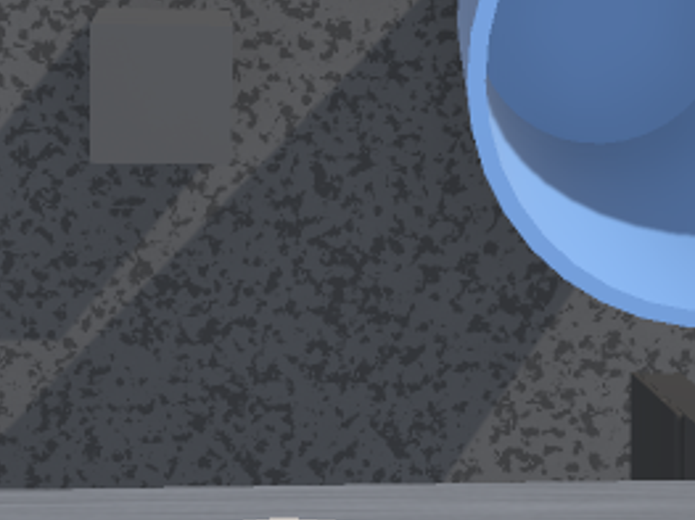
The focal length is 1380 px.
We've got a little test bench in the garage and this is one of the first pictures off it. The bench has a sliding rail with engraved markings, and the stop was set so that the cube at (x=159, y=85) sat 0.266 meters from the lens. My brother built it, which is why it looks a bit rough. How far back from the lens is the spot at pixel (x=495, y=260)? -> 0.314 meters
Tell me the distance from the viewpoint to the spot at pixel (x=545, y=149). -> 0.29 meters
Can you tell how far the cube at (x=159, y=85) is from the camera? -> 0.266 meters
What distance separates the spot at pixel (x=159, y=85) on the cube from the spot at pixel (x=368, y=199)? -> 0.061 meters
